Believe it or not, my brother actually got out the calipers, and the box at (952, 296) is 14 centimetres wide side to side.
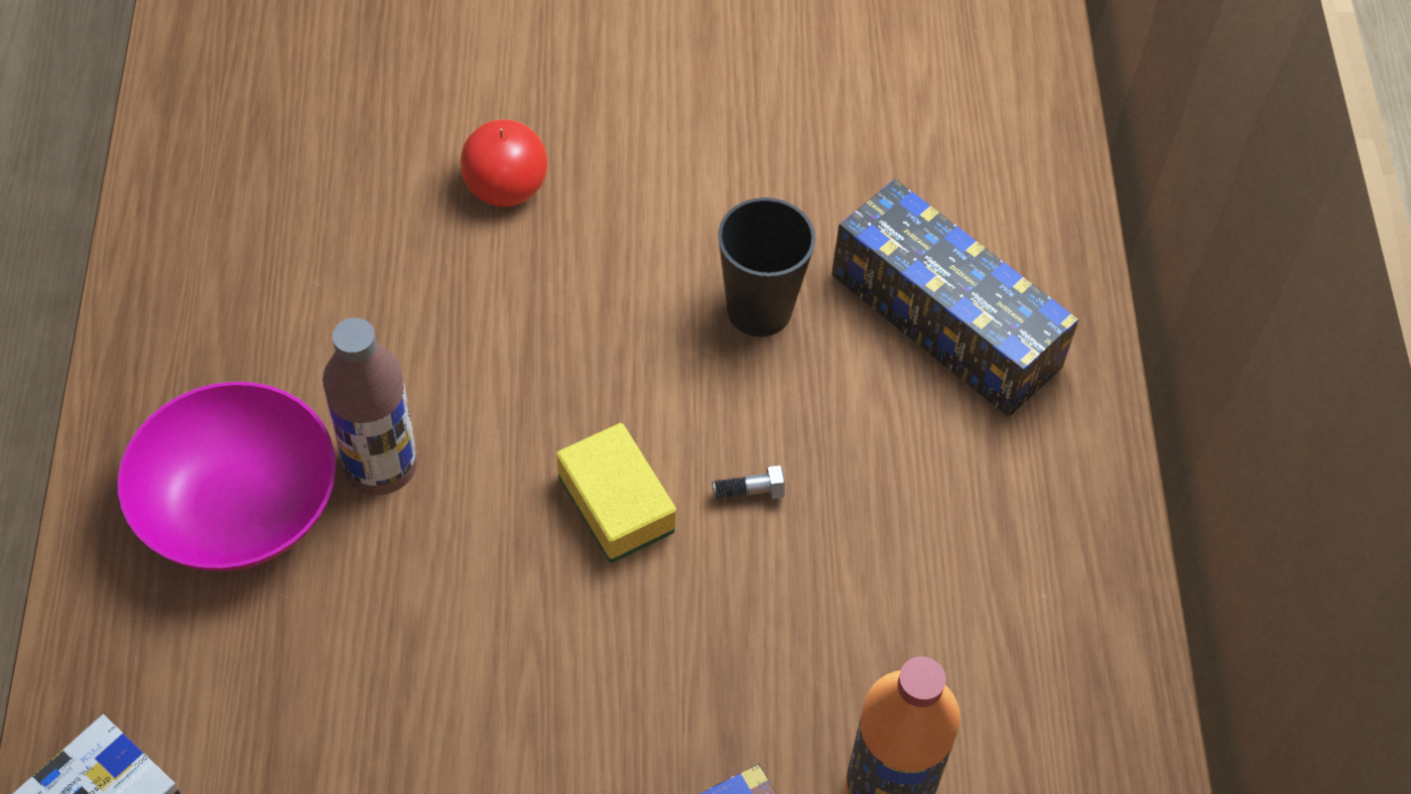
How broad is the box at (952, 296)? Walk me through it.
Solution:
Real size ≈ 14.0 cm (as stated)
No estimate is needed, so the answer is 14.0 cm.
